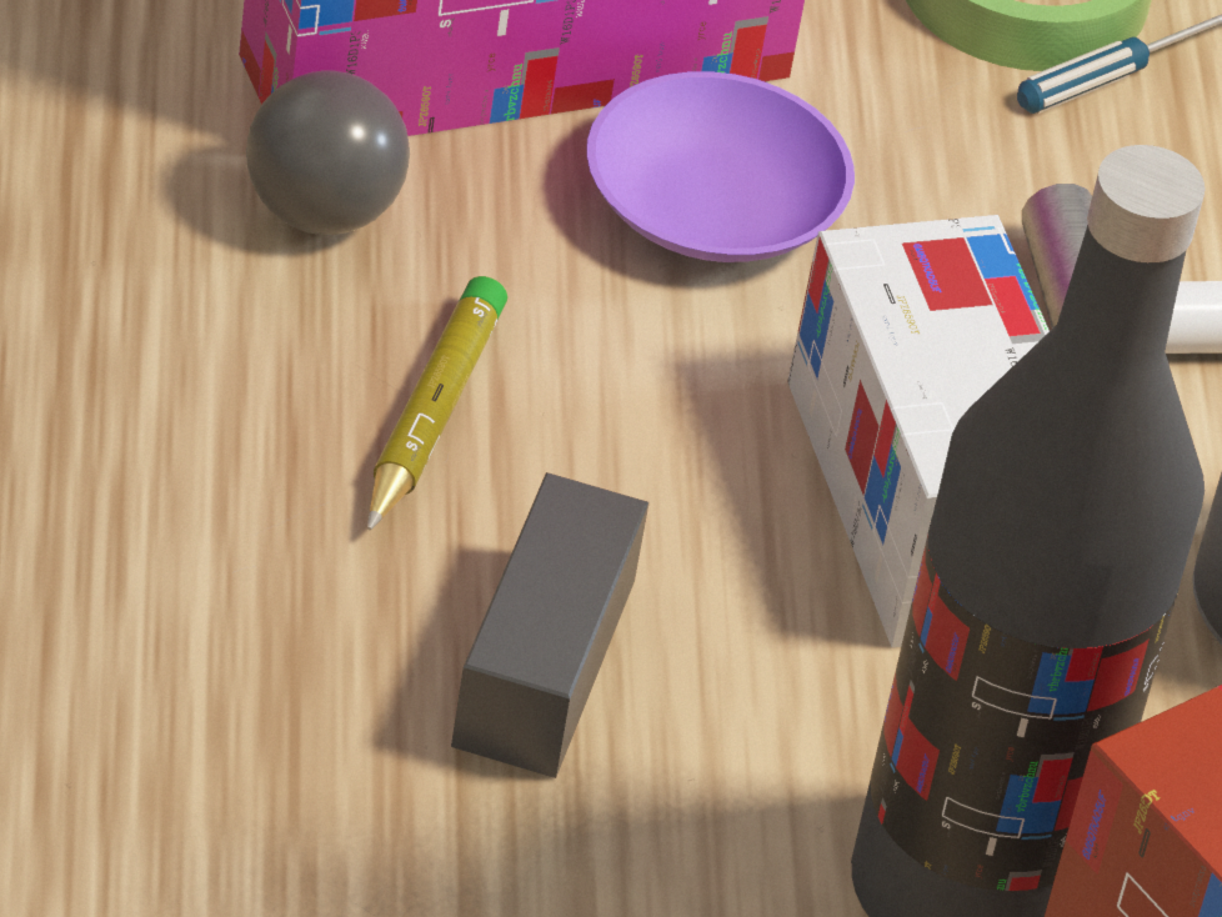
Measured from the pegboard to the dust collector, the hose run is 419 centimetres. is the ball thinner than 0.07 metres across Yep
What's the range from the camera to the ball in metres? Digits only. 1.9
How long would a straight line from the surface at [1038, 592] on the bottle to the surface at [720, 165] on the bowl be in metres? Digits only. 0.4
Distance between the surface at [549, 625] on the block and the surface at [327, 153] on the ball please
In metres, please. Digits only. 0.22
